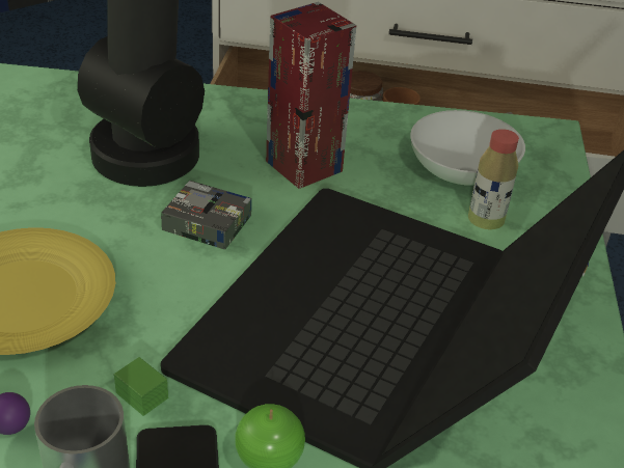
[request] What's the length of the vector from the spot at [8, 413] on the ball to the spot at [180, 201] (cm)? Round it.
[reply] That's roughly 34 cm.
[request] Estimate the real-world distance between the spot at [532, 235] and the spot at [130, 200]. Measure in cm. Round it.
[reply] About 46 cm apart.
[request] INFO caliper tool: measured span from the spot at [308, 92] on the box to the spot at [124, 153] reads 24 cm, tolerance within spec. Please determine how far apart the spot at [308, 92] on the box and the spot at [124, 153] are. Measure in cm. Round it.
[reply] From what you told me, 24 cm.
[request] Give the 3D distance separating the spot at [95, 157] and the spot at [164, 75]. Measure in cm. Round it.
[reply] 15 cm
